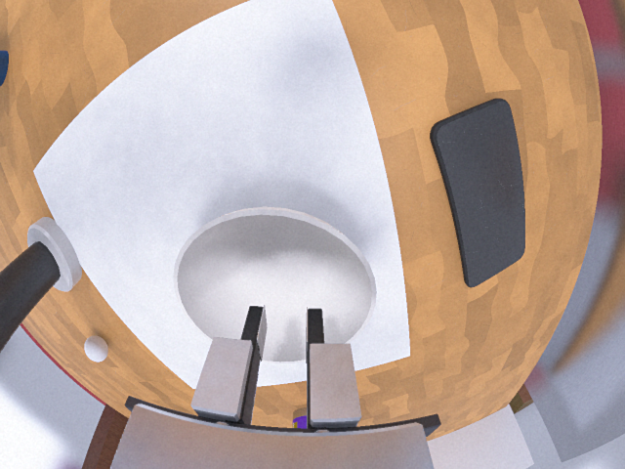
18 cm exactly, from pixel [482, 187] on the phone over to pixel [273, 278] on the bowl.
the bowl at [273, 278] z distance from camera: 19.3 cm
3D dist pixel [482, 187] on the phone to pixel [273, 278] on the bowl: 18 cm
